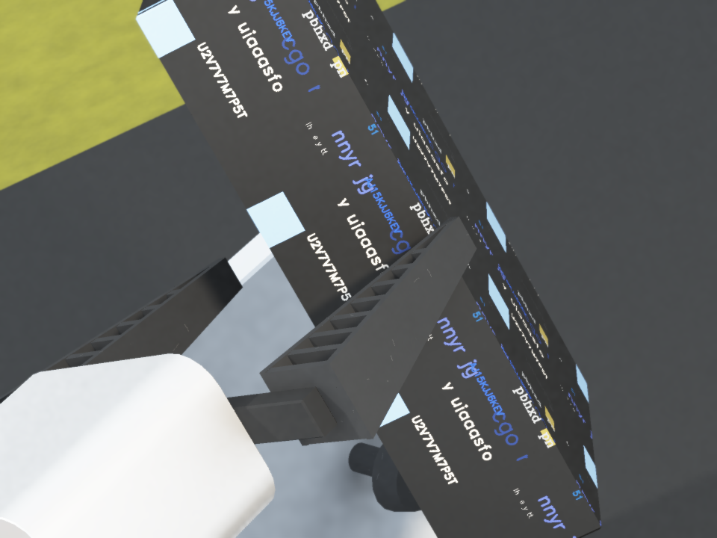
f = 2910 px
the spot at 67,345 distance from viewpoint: 124.5 cm
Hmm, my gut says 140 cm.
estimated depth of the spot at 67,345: 124.5 cm
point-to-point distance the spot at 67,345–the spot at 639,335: 26.3 cm
